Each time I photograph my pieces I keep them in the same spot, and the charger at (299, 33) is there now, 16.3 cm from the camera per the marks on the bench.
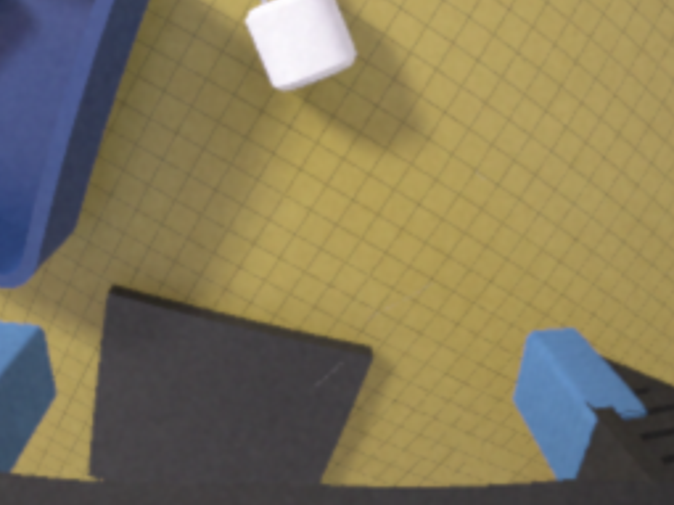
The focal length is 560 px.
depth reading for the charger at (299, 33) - 16.3 cm
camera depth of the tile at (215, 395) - 23.5 cm
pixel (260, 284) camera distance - 22.5 cm
